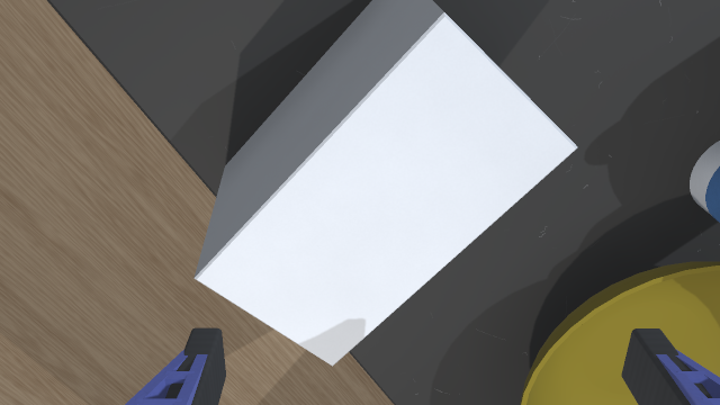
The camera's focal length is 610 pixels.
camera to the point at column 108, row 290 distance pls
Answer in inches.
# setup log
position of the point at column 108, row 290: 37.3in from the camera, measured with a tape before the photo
37.3
